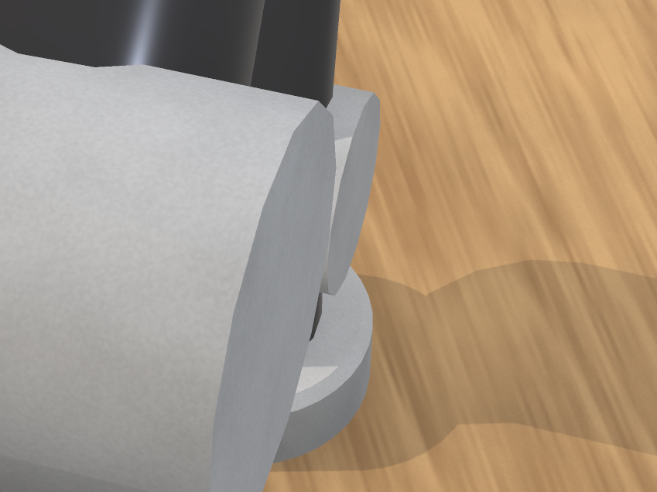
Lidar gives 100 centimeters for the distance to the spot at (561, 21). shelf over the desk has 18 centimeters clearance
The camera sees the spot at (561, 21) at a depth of 100 centimeters.
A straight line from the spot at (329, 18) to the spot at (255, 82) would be 3 centimeters long.
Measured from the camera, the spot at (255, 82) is 70 centimeters away.
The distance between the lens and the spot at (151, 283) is 31 centimeters.
